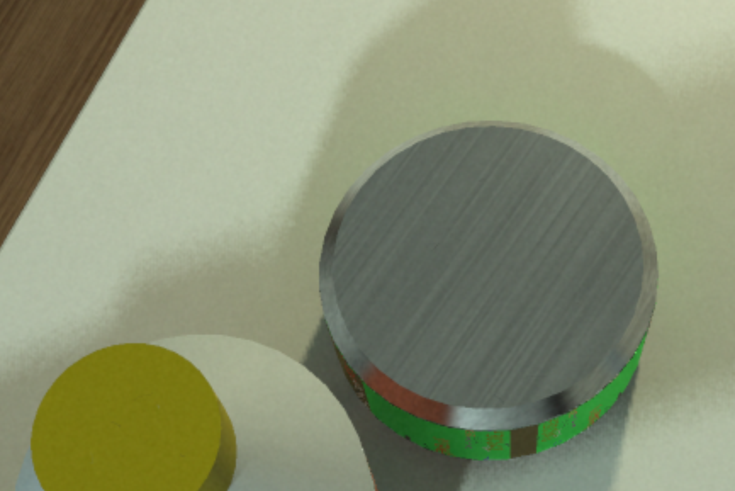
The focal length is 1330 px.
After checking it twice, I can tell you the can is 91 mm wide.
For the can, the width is 91 mm.
